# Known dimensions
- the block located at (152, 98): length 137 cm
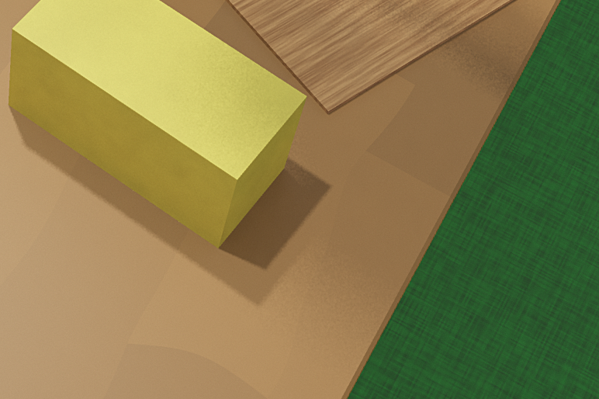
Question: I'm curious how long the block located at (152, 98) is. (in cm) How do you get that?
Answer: 137 cm can't be right, so I'll go by the picture.
Depth: about 78.3 cm
Opposite edges: (29, 12), (273, 180)
Size in the image = sqrt((273 - 29)^2 + (180 - 12)^2) = 296 px
Focal length: about 1720 px
Physical size = depth * size in the image / focal length = 78.3 * 296 / 1720 = 13.5 cm
